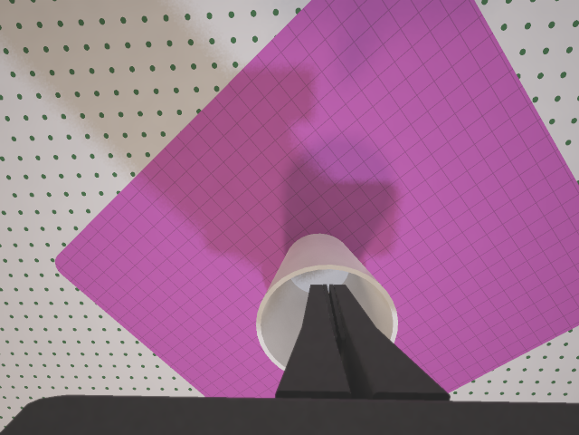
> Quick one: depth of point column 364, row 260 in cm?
25.7 centimeters.
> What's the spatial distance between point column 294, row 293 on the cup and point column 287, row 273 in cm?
8.9 centimeters.
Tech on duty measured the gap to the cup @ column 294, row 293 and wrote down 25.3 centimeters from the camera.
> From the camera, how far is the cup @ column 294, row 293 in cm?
25.3 centimeters.
